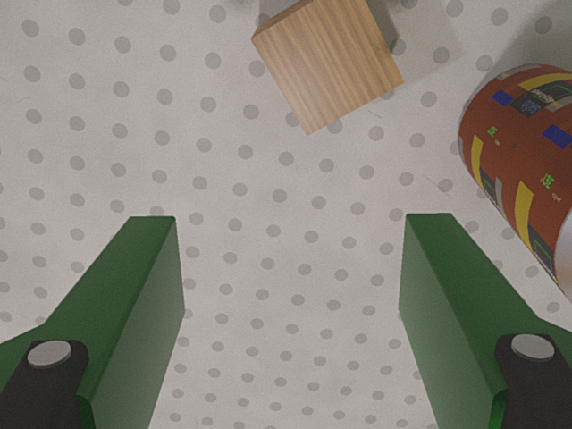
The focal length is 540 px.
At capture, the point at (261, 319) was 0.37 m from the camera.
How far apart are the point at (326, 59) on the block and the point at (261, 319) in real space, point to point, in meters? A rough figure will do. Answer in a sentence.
The direct distance between the point at (326, 59) on the block and the point at (261, 319) works out to 0.19 m.
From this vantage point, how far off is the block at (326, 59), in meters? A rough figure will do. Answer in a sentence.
The distance from the camera to the block at (326, 59) is 0.24 m.
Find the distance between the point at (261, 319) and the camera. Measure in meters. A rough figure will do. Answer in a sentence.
The scene depth at the point at (261, 319) is 0.37 m.
